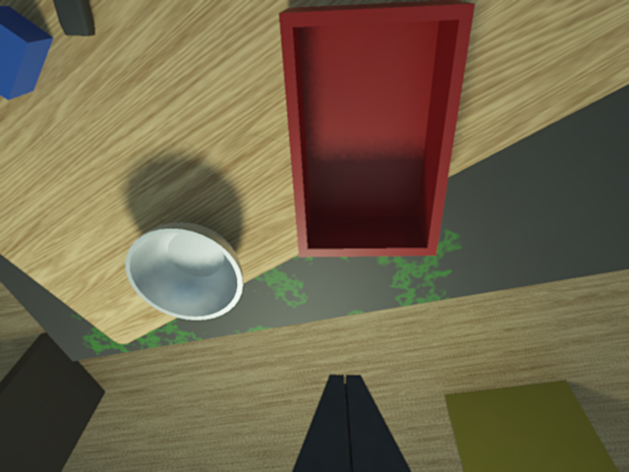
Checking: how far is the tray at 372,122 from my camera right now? 0.25 m
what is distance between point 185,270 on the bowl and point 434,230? 0.2 m
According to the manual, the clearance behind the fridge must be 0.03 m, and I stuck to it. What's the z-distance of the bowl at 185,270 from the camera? 0.33 m
